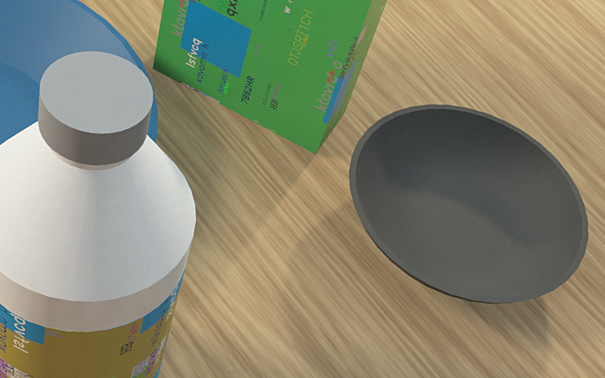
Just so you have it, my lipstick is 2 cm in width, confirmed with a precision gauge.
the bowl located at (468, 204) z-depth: 52 cm
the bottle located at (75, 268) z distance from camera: 30 cm
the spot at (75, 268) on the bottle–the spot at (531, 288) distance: 24 cm
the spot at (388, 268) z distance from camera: 49 cm
